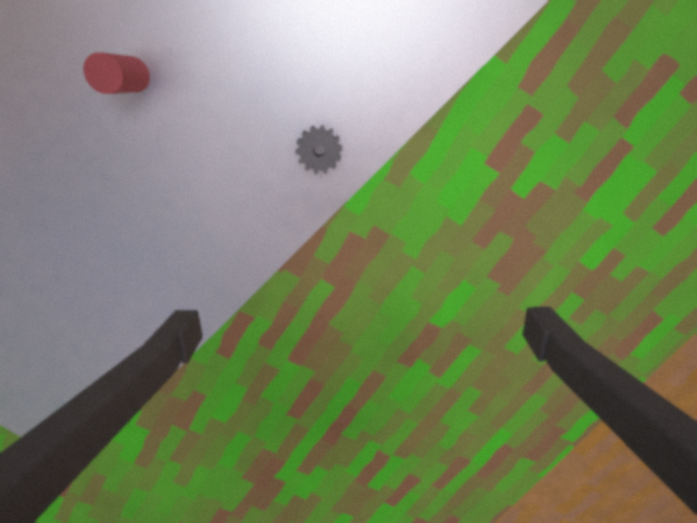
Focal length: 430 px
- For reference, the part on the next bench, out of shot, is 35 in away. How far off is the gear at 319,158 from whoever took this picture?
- Approx. 11 in
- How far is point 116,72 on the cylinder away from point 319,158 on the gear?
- Approx. 5 in
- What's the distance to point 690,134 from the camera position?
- Approx. 11 in
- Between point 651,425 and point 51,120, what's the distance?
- Approx. 14 in
